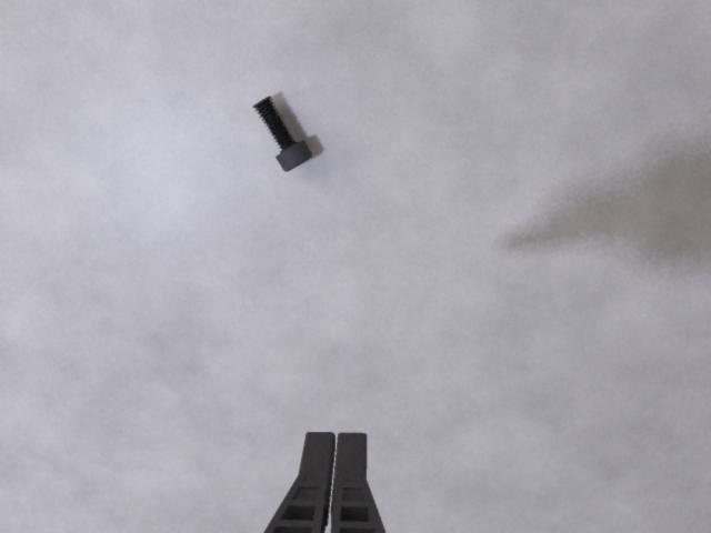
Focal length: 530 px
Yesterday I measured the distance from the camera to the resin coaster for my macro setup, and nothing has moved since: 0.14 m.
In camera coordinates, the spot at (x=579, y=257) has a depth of 0.318 m.
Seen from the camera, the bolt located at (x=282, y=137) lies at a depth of 0.288 m.
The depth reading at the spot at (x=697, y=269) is 0.317 m.
